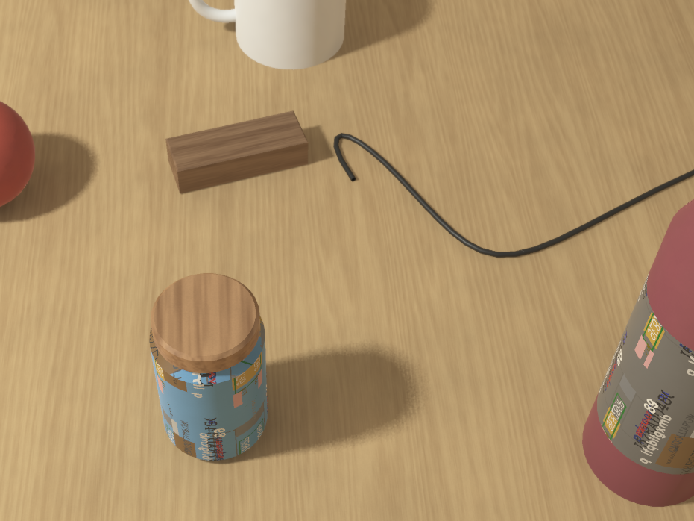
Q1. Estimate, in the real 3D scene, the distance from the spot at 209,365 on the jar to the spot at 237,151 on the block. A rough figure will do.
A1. 10 inches

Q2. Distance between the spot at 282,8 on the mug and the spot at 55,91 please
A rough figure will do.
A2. 7 inches

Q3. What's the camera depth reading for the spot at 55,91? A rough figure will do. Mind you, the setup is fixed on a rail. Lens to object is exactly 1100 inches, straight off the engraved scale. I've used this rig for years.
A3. I think there's been a mix-up: it looks like 32 inches, not 1100 inches.

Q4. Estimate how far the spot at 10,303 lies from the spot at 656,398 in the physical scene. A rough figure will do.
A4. 16 inches

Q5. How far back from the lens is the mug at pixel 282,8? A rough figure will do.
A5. 32 inches

